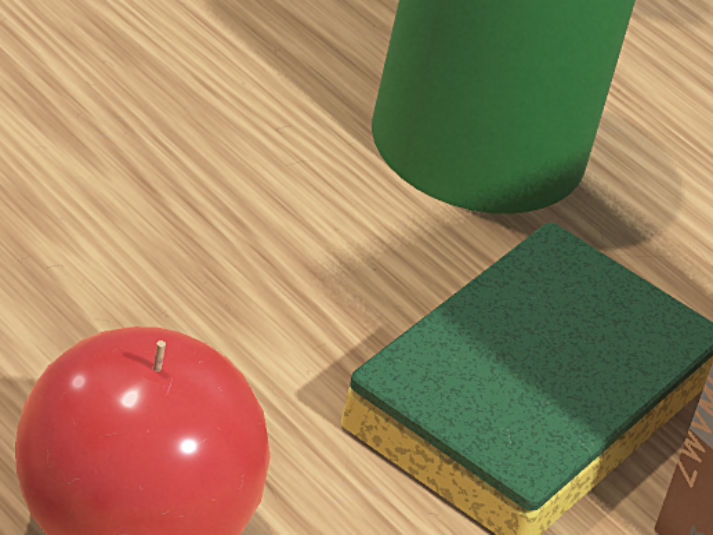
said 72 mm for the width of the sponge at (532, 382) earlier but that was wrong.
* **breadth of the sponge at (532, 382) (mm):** 77
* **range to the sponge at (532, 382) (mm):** 885
